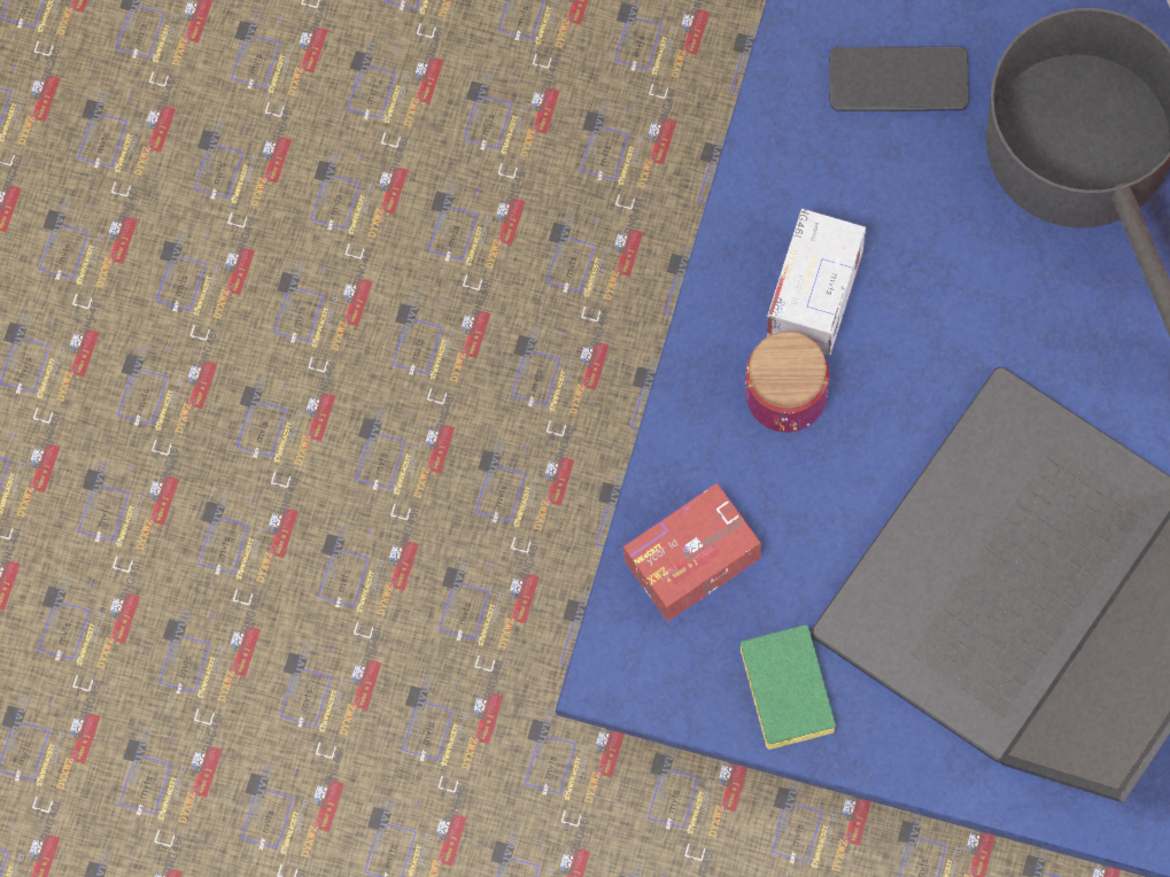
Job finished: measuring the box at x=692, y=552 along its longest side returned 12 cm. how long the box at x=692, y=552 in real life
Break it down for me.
Actual span ≈ 12.0 cm (your figure)
There's nothing to calculate: the length is 12.0 cm.
